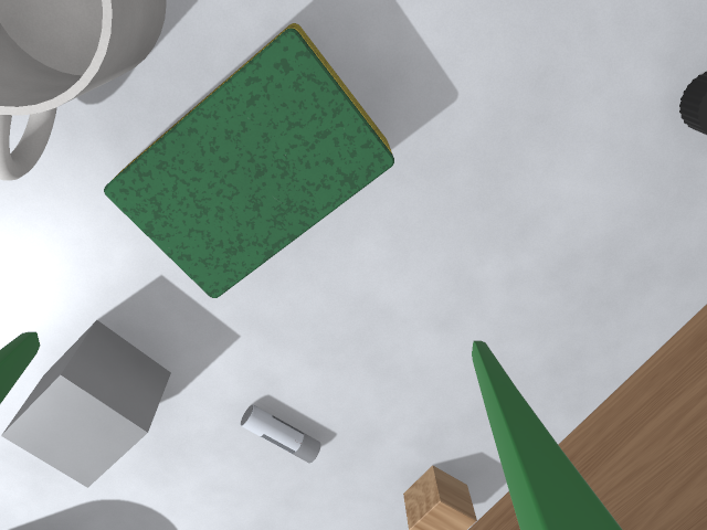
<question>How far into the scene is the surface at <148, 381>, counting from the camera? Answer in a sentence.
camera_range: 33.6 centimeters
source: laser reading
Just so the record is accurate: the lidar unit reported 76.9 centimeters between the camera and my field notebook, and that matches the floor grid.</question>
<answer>The camera is separated from the surface at <148, 381> by 33.6 centimeters.</answer>
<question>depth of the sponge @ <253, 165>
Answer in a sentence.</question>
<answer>Seen from the camera, the sponge @ <253, 165> lies at a depth of 26.9 centimeters.</answer>
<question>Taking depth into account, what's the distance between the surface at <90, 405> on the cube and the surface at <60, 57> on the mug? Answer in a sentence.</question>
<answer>The 3D distance between the surface at <90, 405> on the cube and the surface at <60, 57> on the mug comes to 16.5 centimeters.</answer>
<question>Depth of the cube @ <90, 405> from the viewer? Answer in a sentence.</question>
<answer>The depth of the cube @ <90, 405> is 30.1 centimeters.</answer>
